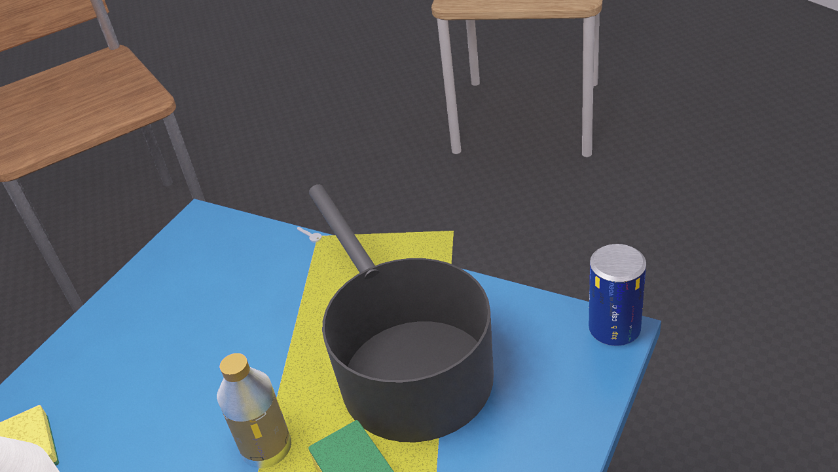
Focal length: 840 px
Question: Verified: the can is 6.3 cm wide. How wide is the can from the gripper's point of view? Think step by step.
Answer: Physical size = 6.3 cm (given)
There's nothing to calculate: the width is 6.3 cm.
